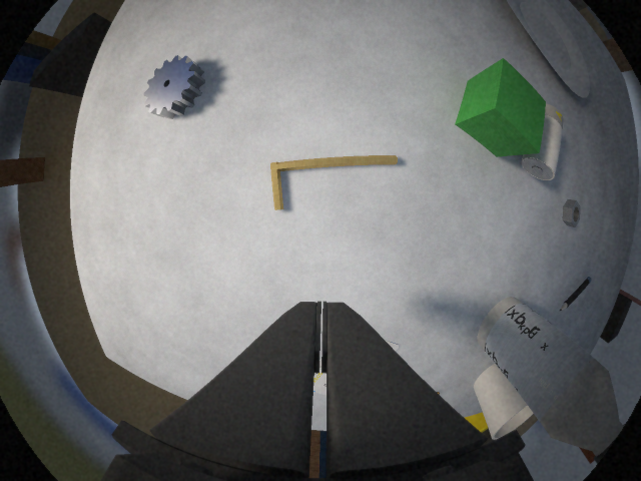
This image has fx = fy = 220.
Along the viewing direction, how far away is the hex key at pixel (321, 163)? approximately 12.8 cm
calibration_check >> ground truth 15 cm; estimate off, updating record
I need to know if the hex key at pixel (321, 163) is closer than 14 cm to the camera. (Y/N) N
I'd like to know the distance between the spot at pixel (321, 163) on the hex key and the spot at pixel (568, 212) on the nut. approximately 30.4 cm
